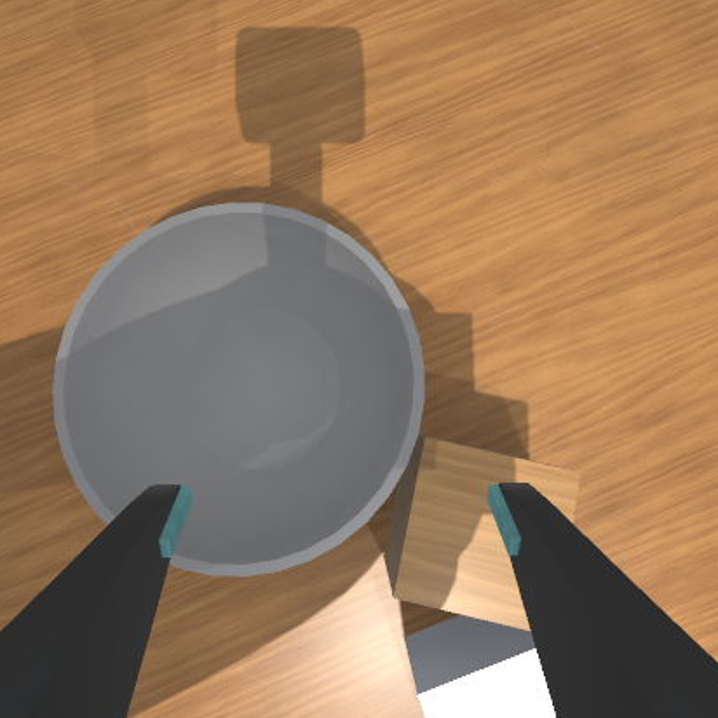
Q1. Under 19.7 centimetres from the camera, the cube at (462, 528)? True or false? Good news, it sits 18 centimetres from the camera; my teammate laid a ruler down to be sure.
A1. true

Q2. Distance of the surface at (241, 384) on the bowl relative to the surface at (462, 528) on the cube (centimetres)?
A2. 10.7 centimetres

